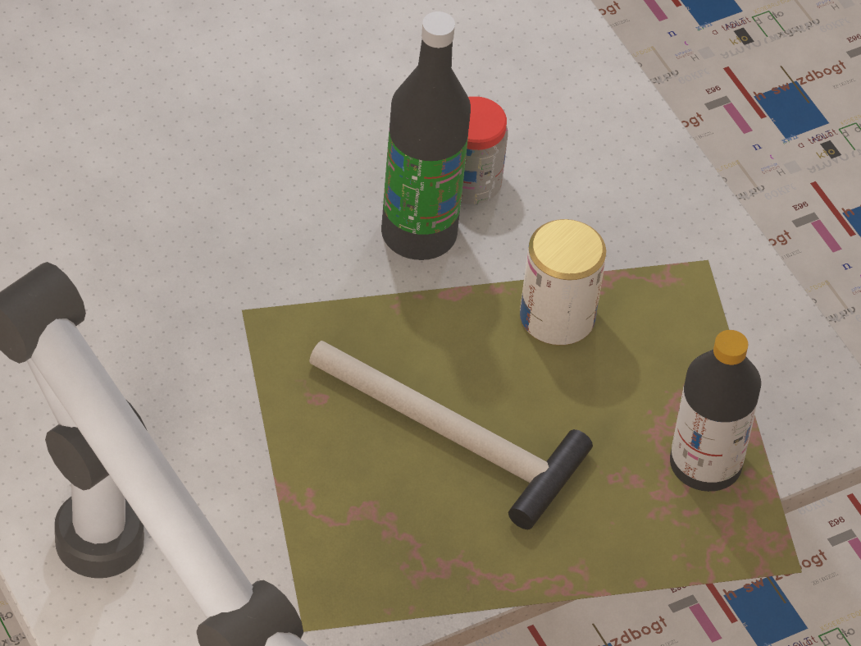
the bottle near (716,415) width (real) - 7 cm
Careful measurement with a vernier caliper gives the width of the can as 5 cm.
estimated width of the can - 5 cm
